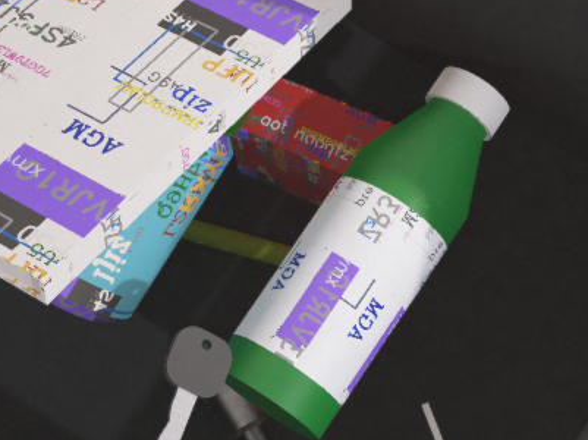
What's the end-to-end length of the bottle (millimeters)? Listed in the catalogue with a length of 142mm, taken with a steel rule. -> No need to estimate: it's 142mm.
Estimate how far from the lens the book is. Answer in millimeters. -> 590mm.
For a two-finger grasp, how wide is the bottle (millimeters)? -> 45mm
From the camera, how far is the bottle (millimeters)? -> It's 612mm away.
